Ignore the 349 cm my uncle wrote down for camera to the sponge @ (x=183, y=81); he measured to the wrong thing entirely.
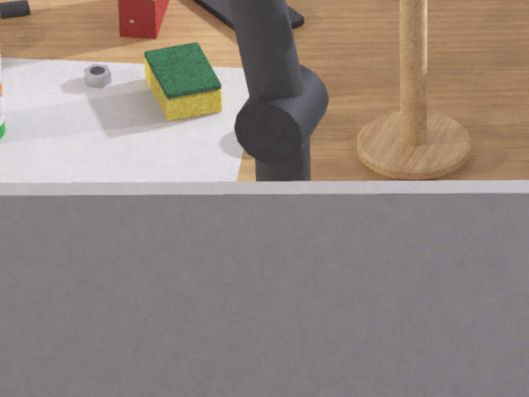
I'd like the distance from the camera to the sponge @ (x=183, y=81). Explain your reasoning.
Physical size: about 7.0 cm
Endpoints: (150, 87), (215, 75)
Size in pixels = sqrt((215 - 150)^2 + (87 - 75)^2) = 66 px
Focal length: about 3710 px
Distance from the camera = focal length * physical size / size in pixels = 3710 * 7.0 / 66 = 393.5 cm
